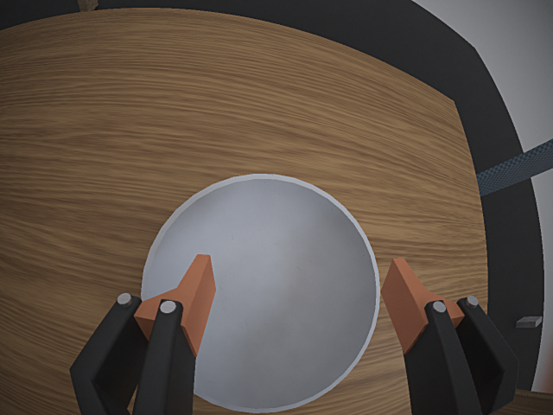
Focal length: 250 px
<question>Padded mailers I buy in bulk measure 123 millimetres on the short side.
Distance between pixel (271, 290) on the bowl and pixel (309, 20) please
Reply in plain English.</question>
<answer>Measured in 3D, the distance from pixel (271, 290) on the bowl to pixel (309, 20) is 2213 millimetres.</answer>
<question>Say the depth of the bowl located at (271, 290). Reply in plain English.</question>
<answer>Measured from the camera, the bowl located at (271, 290) is 156 millimetres away.</answer>
